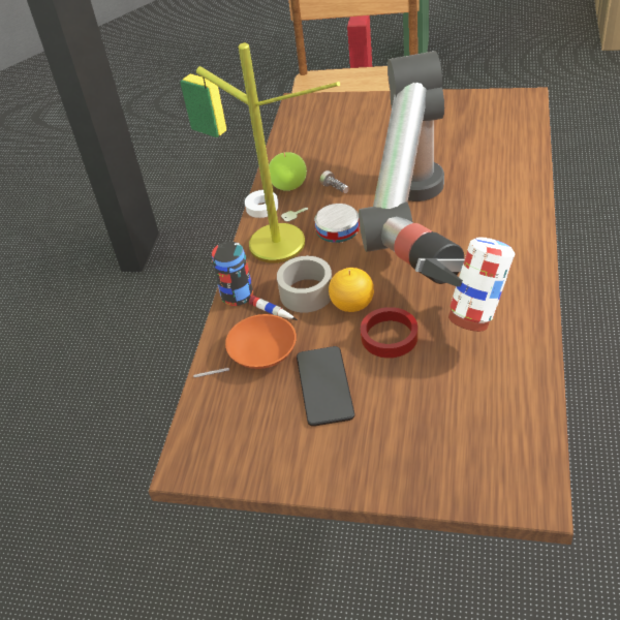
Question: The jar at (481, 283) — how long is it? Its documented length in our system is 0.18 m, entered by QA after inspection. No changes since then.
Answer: 0.18 m

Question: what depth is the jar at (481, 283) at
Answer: 1.62 m

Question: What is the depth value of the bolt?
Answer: 2.18 m

